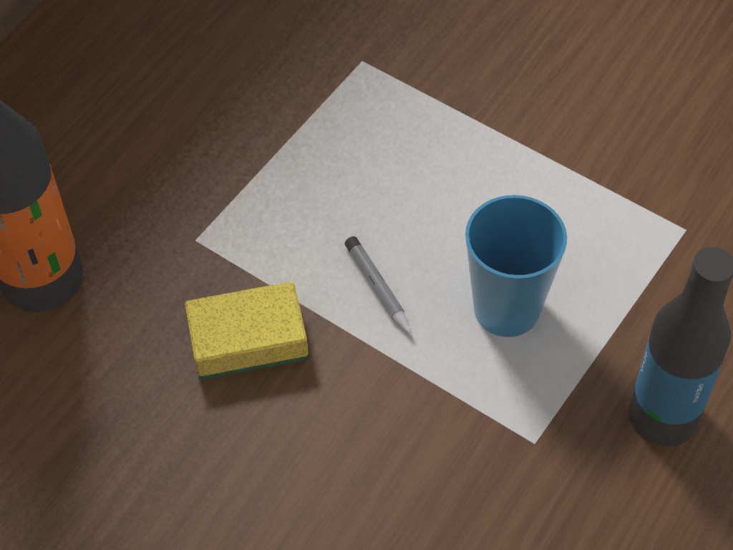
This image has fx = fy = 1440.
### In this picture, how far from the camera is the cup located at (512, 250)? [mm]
1273 mm

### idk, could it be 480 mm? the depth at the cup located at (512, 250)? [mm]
1273 mm

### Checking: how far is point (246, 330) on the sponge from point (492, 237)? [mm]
228 mm

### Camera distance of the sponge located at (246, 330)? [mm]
1246 mm

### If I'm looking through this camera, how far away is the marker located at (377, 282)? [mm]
1297 mm

